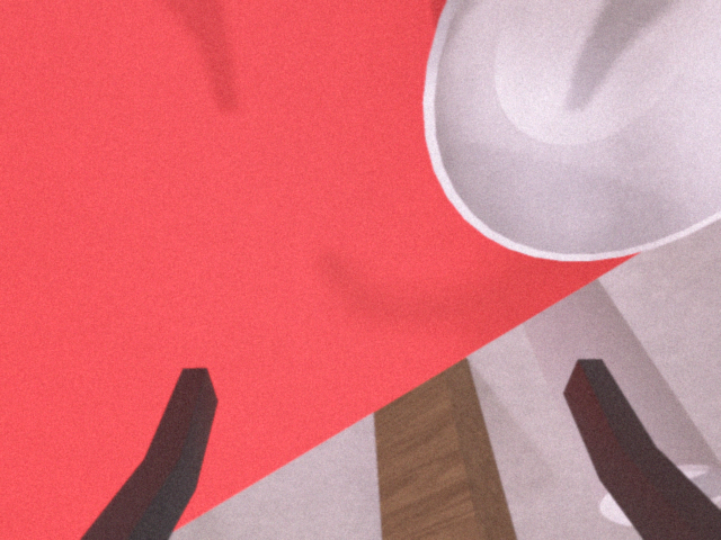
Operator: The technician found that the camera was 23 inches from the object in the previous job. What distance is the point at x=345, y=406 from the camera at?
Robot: 11.5 inches
